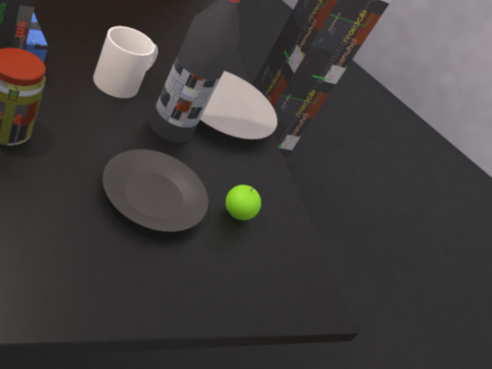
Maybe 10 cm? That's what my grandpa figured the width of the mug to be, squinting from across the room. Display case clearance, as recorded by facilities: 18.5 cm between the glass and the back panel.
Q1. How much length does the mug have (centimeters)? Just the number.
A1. 14

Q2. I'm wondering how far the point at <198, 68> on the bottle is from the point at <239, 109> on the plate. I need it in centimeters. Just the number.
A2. 29.7

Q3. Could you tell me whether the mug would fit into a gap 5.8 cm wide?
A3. No.

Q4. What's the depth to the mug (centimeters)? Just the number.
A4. 98.6

